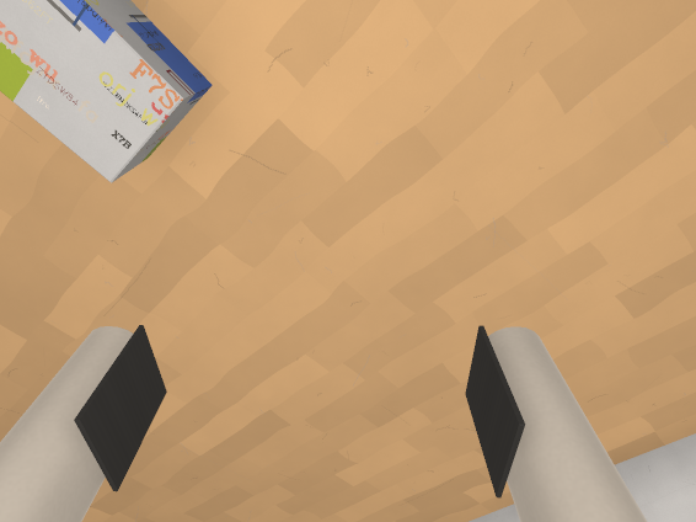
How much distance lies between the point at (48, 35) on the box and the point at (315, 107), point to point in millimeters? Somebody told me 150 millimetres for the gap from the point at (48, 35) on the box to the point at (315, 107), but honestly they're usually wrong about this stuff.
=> ~117 millimetres
